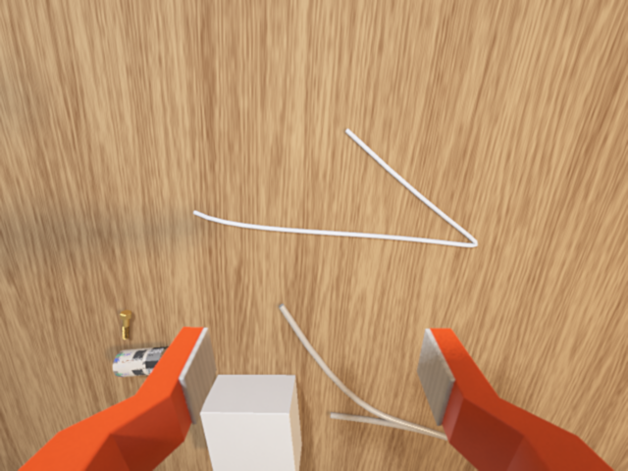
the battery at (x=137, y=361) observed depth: 28.6 centimeters
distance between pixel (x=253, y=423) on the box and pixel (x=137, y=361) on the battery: 13.1 centimeters
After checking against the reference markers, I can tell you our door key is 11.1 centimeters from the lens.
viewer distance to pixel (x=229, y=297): 28.3 centimeters
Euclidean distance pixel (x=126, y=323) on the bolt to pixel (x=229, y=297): 11.2 centimeters
